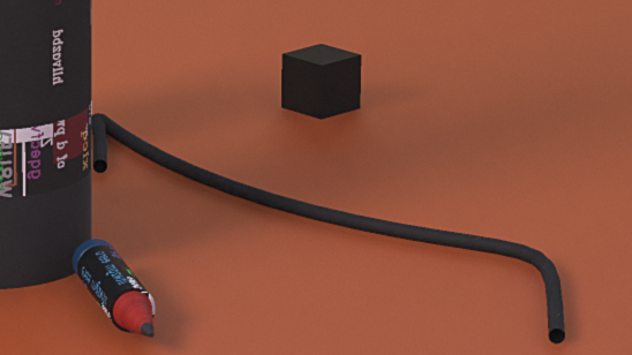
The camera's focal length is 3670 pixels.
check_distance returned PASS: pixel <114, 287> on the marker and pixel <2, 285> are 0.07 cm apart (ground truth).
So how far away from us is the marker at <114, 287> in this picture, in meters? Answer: 1.47 m.
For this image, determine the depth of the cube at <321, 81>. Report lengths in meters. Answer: 1.75 m.
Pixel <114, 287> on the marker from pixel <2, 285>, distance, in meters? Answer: That 0.07 cm doesn't fit this picture. I'd estimate 0.07 m.
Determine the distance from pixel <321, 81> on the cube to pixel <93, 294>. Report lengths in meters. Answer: 0.29 m.
